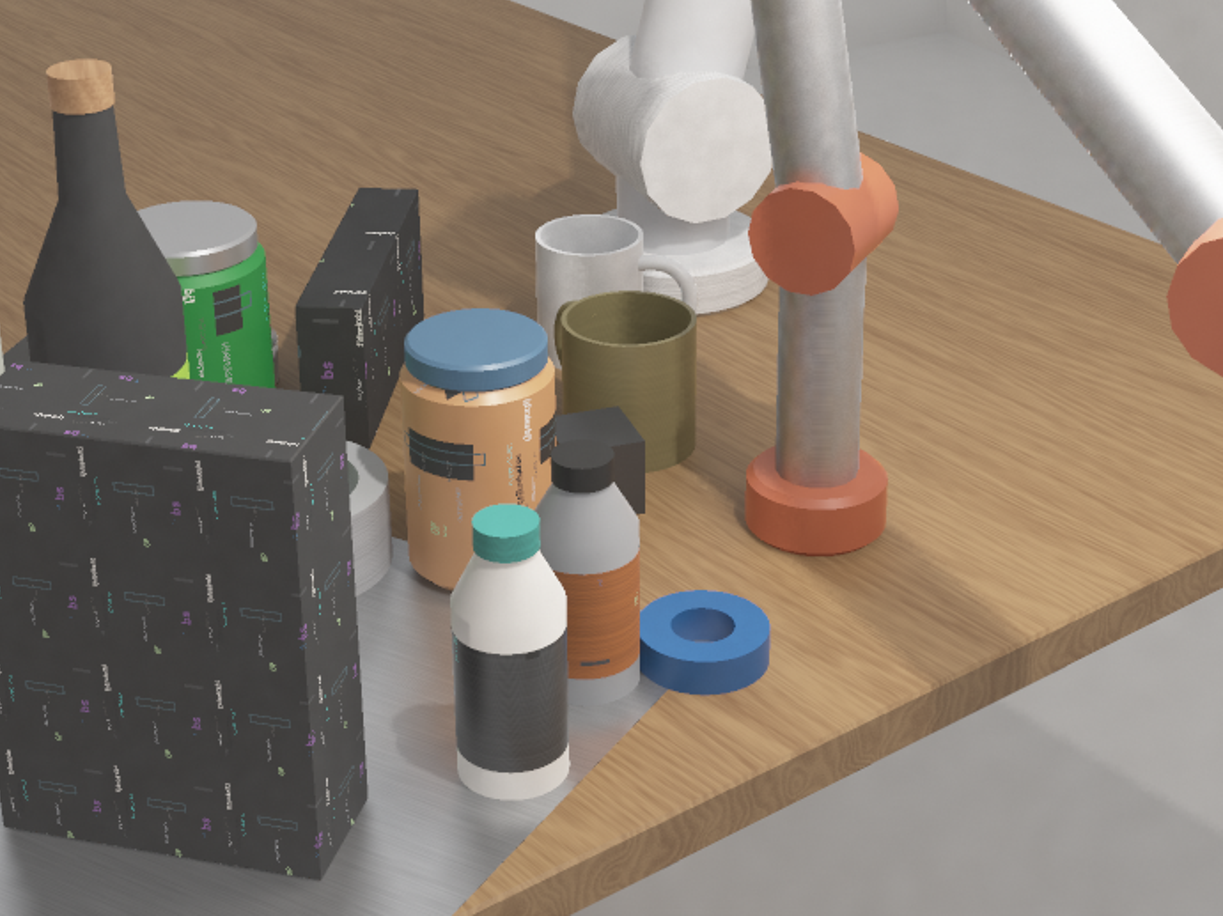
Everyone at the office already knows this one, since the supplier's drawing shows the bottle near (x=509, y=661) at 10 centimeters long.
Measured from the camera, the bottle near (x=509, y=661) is 75 centimeters away.
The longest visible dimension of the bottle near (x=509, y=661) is 10 centimeters.
